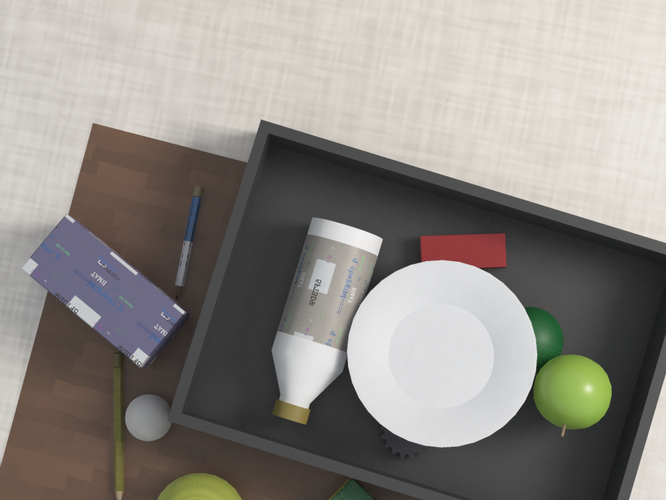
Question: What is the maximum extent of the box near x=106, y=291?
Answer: 0.13 meters.

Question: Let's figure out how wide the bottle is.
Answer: 0.06 meters.

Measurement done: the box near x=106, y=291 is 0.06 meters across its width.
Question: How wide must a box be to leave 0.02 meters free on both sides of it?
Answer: 0.1 meters.

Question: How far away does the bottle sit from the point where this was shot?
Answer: 1.49 meters.

